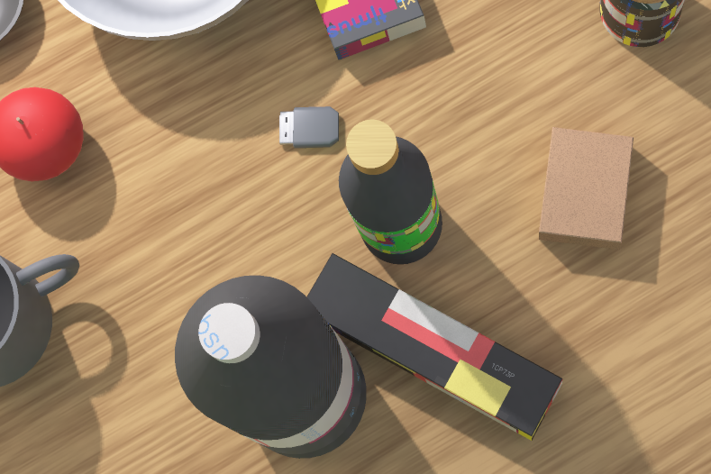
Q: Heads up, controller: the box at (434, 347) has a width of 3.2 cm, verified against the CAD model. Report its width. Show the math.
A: True size = 3.2 cm, as given
Answer: 3.2 cm
